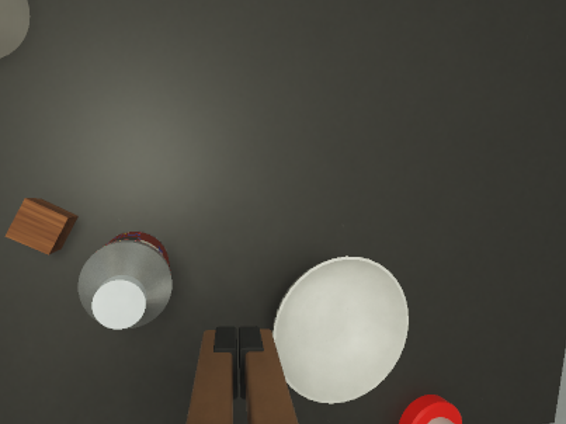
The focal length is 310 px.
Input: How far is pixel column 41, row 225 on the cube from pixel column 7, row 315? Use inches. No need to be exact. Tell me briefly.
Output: 4 in or so.
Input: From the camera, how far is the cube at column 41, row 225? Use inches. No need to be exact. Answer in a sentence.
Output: It's about 9 in away.
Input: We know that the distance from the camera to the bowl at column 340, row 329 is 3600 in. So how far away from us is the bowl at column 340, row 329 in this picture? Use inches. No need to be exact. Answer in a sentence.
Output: I think there's been a mix-up: it looks like 15 in, not 3600 in.
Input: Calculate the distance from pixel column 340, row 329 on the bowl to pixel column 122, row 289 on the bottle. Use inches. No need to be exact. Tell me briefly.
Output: approx 11 in
